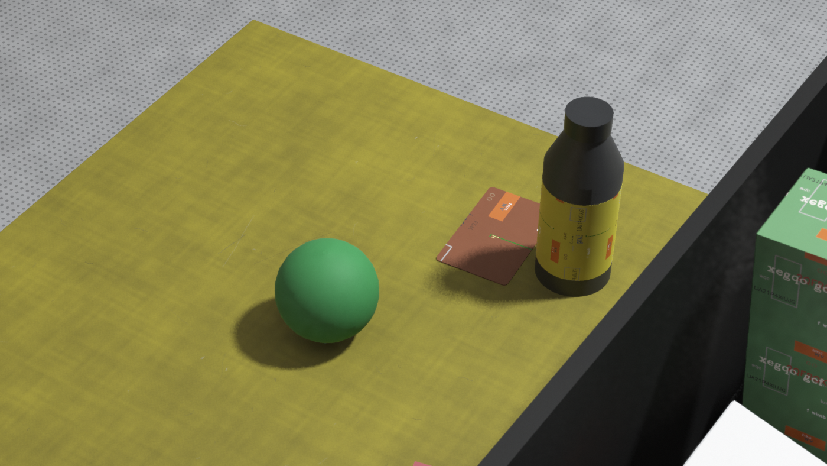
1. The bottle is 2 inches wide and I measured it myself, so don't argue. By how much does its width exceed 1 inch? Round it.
1 inch.
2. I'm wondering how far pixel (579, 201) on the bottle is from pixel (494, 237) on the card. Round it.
4 inches.
